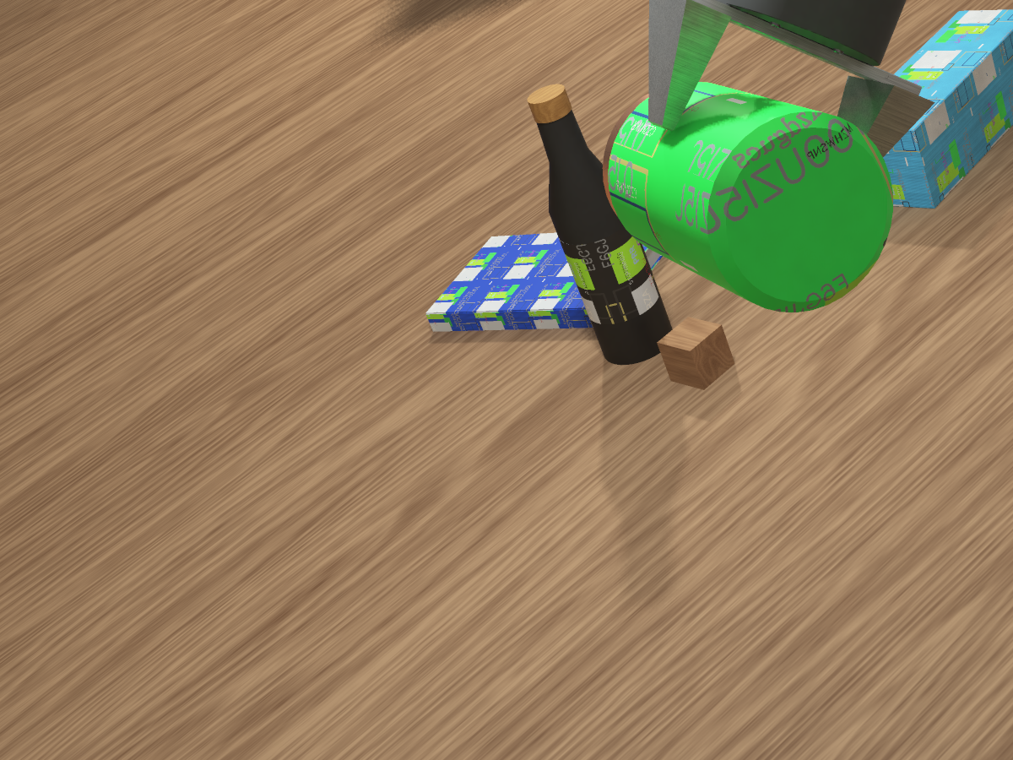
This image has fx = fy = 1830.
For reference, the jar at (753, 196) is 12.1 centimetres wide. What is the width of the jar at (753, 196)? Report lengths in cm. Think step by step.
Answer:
Actual size ~ 12.1 cm (as stated)
No estimate is needed, so the answer is 12.1 cm.
